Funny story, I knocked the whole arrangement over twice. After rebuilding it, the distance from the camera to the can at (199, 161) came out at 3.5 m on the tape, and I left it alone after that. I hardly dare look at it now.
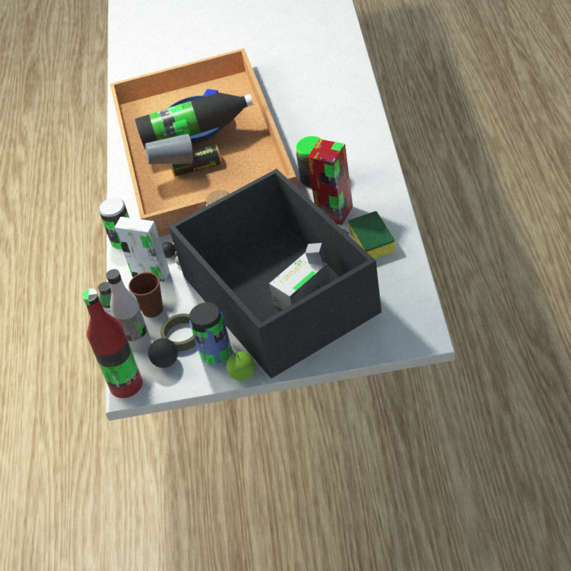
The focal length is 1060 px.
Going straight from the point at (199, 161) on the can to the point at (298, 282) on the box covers 0.7 m.
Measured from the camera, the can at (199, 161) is 3.5 m away.
